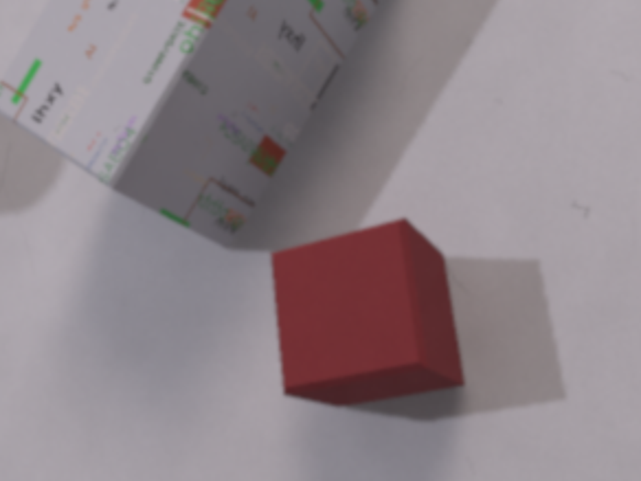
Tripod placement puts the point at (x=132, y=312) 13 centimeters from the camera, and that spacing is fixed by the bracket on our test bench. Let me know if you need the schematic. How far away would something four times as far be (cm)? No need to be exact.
That would be 52 centimeters.
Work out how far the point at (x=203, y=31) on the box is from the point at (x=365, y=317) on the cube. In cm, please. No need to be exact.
I get 4 centimeters.
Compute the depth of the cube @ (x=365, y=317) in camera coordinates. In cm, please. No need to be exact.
9 centimeters.
